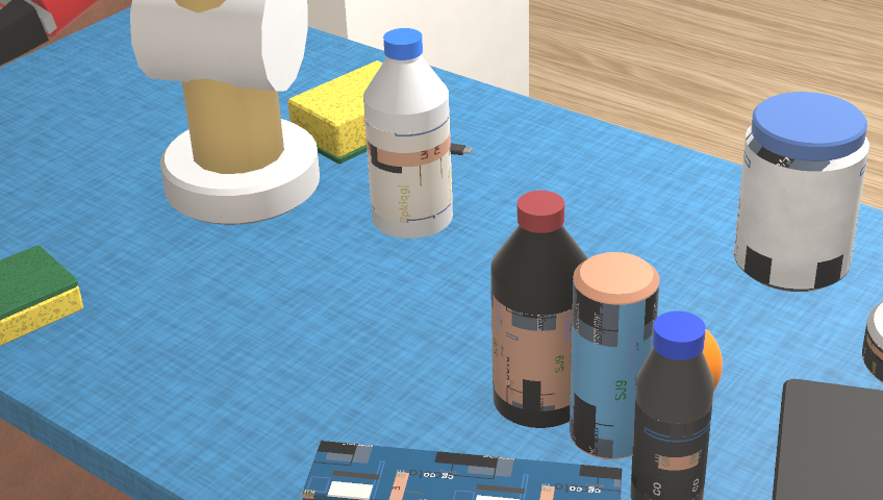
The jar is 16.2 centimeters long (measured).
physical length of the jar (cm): 16.2
